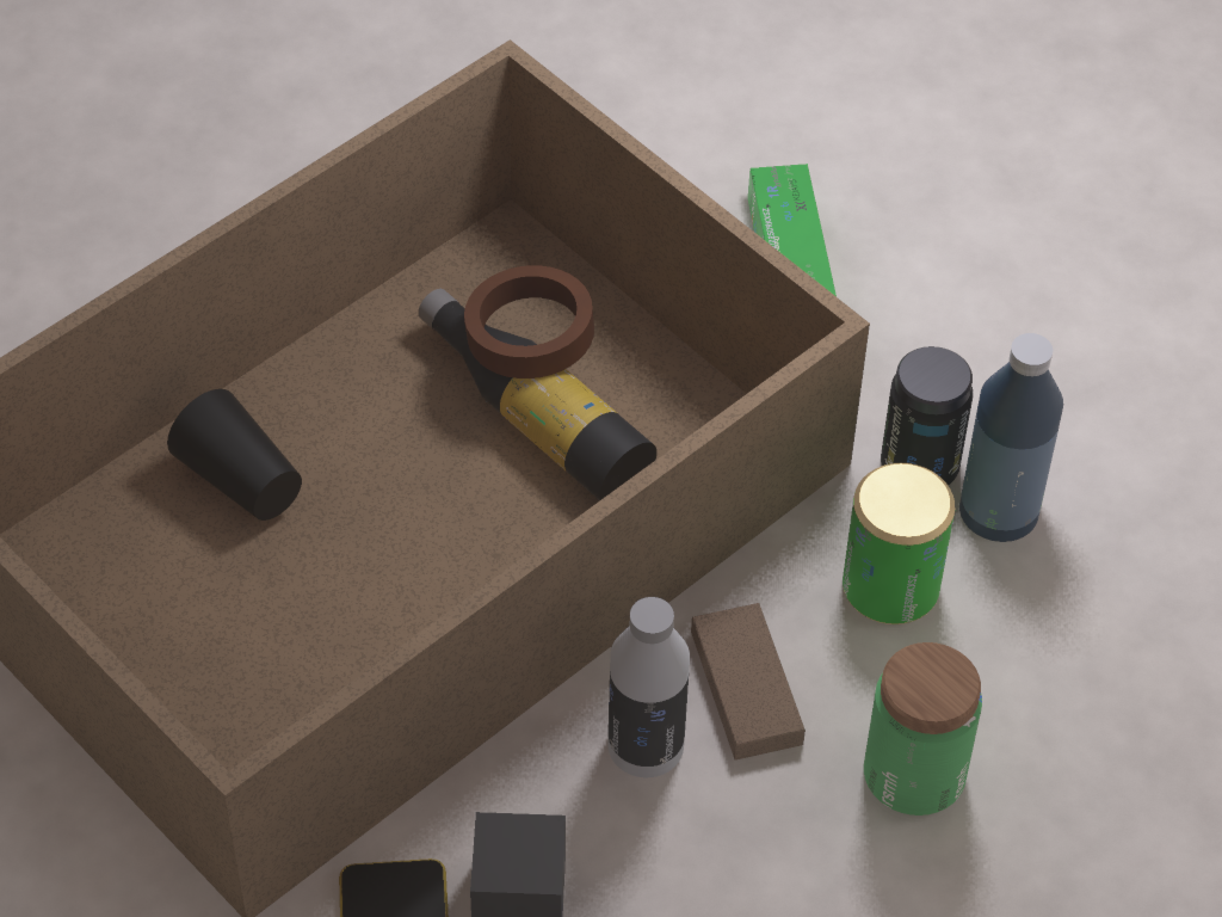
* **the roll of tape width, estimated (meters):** 0.1
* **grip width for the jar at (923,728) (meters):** 0.07
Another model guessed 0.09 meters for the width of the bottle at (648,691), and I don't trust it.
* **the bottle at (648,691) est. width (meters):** 0.05
